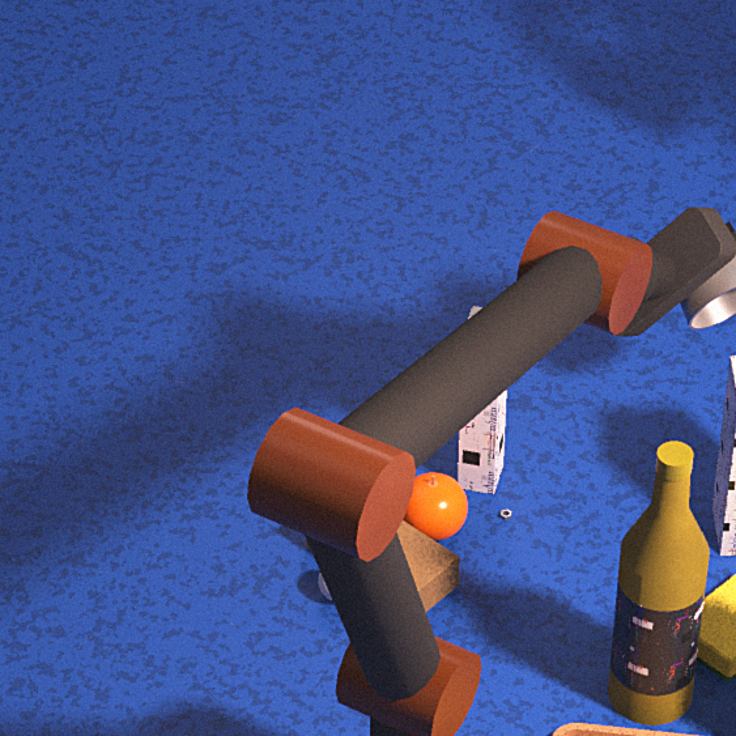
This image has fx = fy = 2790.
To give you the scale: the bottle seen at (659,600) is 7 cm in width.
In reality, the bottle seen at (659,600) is 7 cm wide.
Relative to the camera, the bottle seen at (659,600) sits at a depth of 224 cm.
